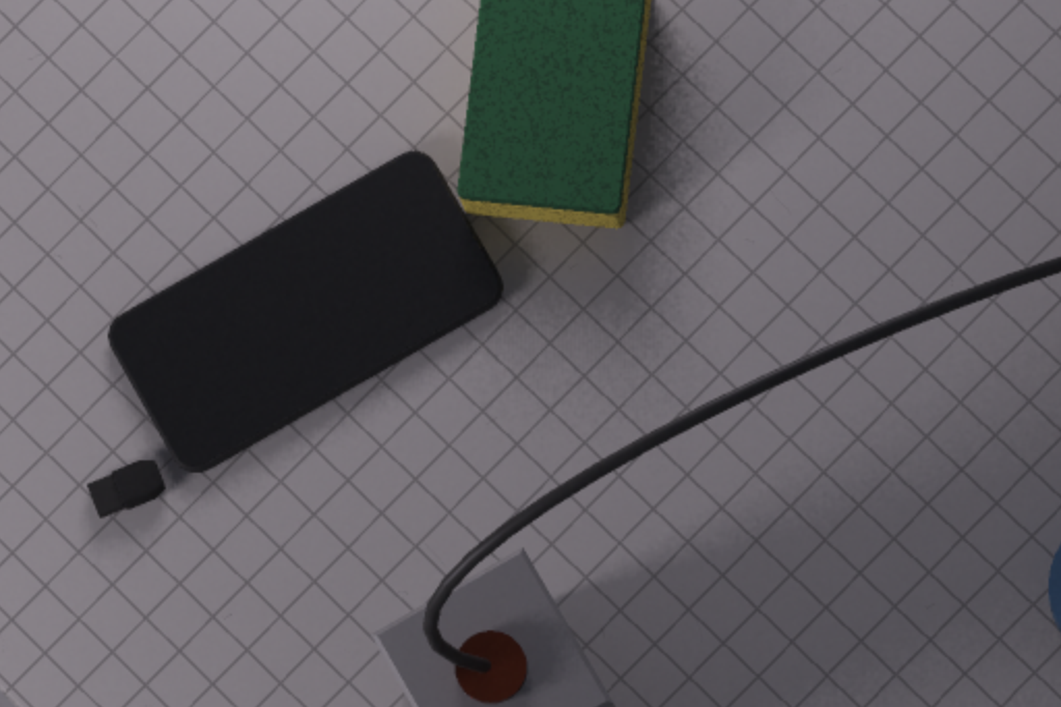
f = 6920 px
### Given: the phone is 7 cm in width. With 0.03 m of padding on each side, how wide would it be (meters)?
Going by the figure you gave, it's 0.13 m.

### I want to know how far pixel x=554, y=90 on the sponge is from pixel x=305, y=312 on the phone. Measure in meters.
Straight line: 0.13 m.

